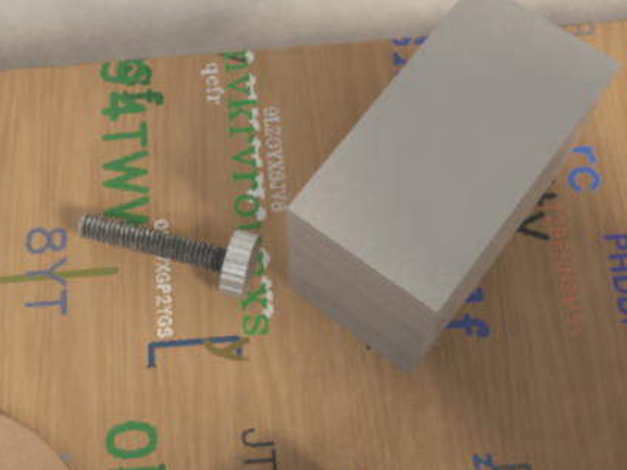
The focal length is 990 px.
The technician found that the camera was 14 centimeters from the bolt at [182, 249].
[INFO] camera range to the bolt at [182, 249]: 14 centimeters
